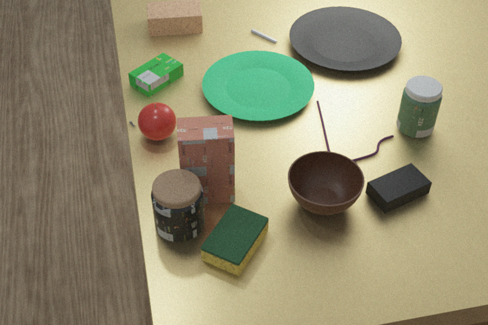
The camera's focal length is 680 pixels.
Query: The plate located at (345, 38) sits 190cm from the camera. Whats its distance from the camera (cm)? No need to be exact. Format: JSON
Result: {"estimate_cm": 190}
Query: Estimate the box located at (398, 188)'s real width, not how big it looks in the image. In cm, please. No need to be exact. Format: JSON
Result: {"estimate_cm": 8}
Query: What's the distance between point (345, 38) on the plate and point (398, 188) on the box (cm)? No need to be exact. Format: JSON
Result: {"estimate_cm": 61}
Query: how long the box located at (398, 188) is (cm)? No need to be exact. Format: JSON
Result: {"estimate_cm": 13}
